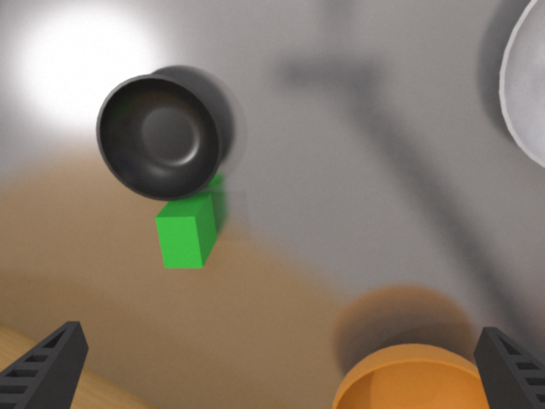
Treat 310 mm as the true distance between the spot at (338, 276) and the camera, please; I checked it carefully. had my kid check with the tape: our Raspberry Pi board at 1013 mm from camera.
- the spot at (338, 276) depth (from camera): 310 mm
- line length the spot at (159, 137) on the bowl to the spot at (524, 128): 204 mm
